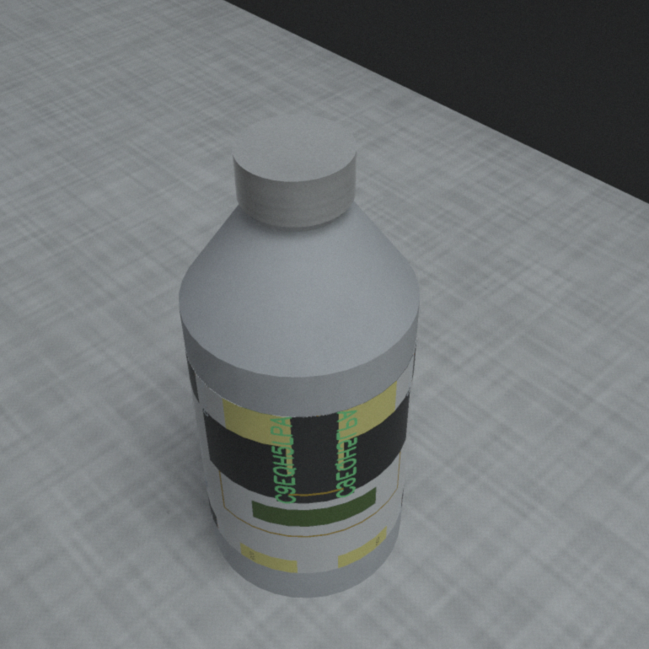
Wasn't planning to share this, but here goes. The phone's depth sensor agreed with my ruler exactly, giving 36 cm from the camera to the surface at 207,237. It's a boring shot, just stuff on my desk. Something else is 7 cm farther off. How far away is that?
43 cm.

